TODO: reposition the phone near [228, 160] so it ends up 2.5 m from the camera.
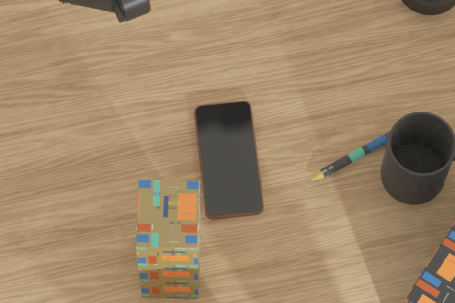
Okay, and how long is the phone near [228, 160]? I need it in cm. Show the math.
Depth ≈ 238.6 cm
Edges: (222, 103), (235, 217)
Size in pixels = √((235 - 222)² + (217 - 103)²) = 115 px
Focal length ≈ 1910 px
Real size = depth × size in pixels / focal length = 238.6 × 115 / 1910 = 14.4 cm
